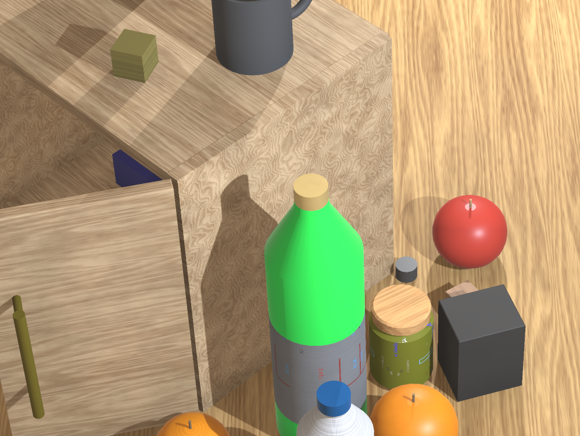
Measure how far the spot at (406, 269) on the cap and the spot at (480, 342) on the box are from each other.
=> Roughly 0.18 m in a straight line.
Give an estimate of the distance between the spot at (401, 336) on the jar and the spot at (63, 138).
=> Looks like 0.48 m.
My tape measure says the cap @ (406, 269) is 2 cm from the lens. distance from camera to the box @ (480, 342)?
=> Depth: 1.88 m.
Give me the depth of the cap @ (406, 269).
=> It looks closer to 2.04 m, so I'd double-check that 2 cm.
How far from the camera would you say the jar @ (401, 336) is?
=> The jar @ (401, 336) sits about 1.89 m away.
